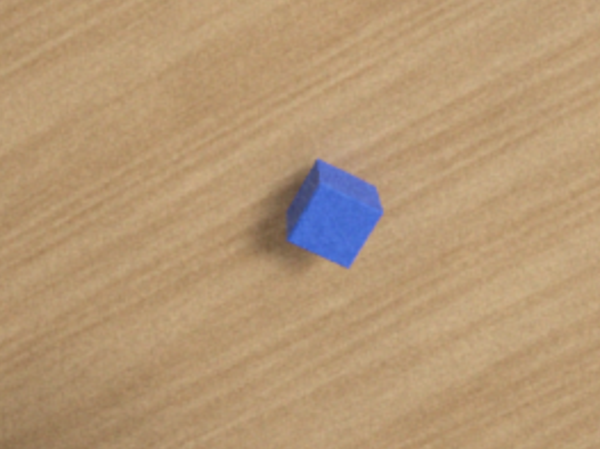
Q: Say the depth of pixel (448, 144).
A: 21.7 cm.
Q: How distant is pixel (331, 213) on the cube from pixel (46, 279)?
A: 9.1 cm.
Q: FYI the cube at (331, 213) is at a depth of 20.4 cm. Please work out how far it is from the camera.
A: 20.4 cm.
